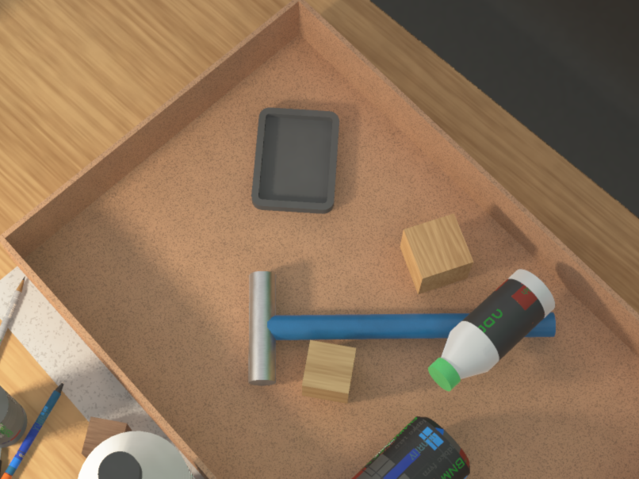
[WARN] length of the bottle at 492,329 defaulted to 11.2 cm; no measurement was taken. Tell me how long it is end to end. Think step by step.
Distance from the camera ~ 117.3 cm
Endpoints: (436, 382), (542, 282)
Apparent size = sqrt((542 - 436)**2 + (382 - 282)**2) = 146 px
Focal length ~ 1230 px
True size = distance from the camera * apparent size / focal length = 117.3 * 146 / 1230 = 13.9 cm
